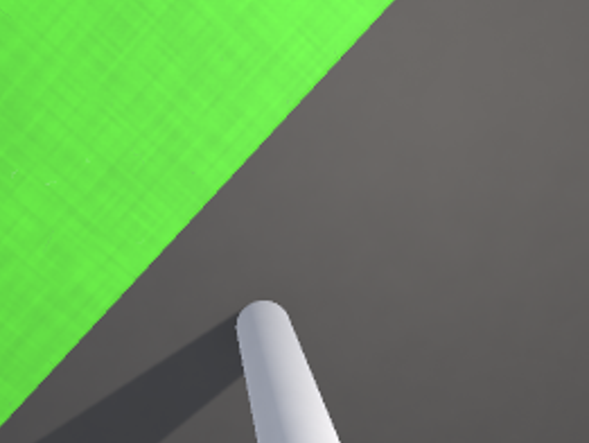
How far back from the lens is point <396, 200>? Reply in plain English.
The depth is 117.9 centimetres.

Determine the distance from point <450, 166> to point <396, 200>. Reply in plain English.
10 centimetres

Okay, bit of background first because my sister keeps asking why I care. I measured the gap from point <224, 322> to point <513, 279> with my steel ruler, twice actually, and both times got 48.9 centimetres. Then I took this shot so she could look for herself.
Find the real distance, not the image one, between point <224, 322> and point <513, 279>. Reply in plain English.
It comes to 48.9 centimetres.

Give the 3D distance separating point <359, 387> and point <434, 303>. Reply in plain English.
It comes to 19.1 centimetres.

